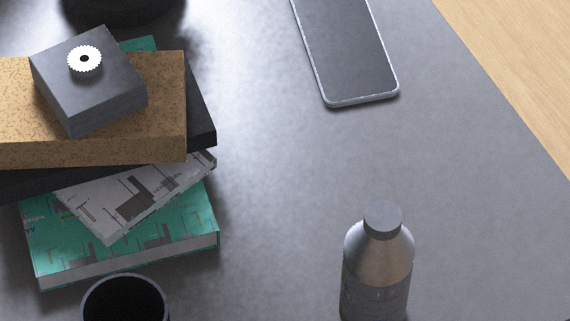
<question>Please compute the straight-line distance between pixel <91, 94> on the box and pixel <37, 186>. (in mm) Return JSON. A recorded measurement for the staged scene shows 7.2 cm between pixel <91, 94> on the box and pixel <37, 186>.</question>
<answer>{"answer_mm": 72}</answer>
